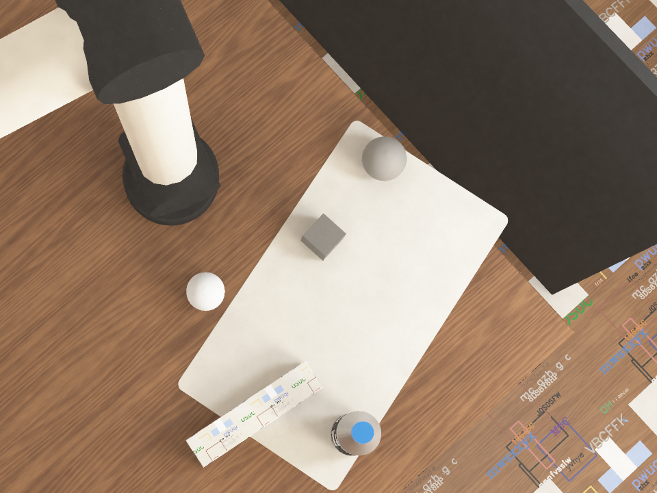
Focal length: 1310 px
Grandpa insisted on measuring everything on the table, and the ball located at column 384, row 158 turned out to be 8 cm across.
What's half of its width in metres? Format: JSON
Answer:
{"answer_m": 0.04}
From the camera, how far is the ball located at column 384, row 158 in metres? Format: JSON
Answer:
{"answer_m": 2.4}
